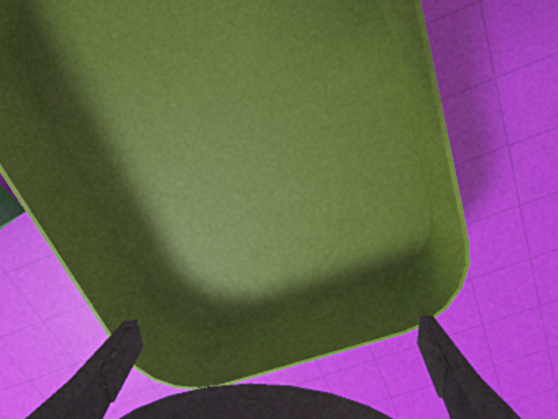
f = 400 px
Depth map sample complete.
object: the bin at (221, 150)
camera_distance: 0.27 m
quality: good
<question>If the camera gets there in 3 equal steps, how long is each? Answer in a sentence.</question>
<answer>That would be 0.09 m.</answer>
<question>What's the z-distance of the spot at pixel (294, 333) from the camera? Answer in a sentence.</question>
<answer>It's 0.28 m away.</answer>
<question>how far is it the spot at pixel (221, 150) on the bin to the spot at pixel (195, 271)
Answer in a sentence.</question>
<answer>I get 0.096 m.</answer>
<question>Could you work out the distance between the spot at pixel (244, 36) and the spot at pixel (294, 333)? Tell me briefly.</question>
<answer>0.199 m</answer>
